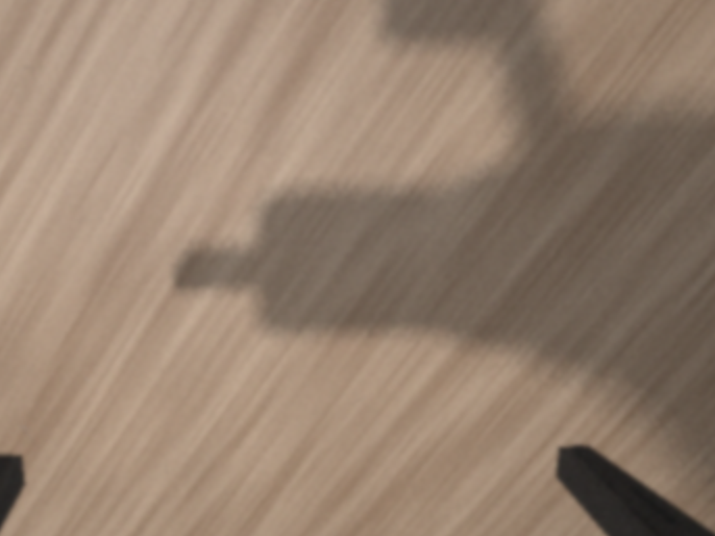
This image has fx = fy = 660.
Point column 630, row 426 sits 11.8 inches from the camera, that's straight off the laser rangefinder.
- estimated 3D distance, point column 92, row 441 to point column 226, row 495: 2.4 inches.
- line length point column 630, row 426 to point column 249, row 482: 6.3 inches.
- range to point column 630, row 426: 11.8 inches.
